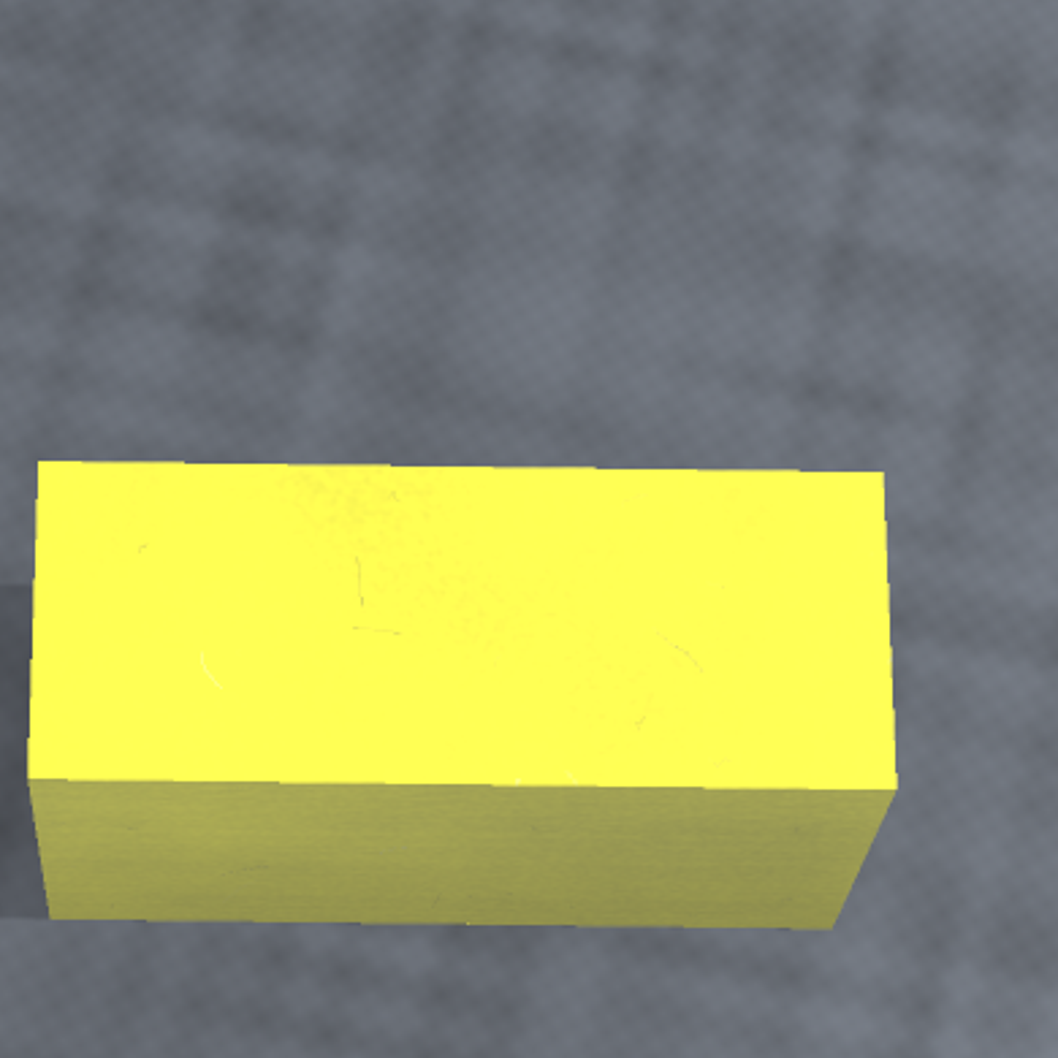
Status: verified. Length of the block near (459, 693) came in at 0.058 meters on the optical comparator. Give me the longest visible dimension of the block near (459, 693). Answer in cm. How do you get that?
Physical span: about 5.8 cm (given)
No estimate is needed, so the answer is 5.8 cm.
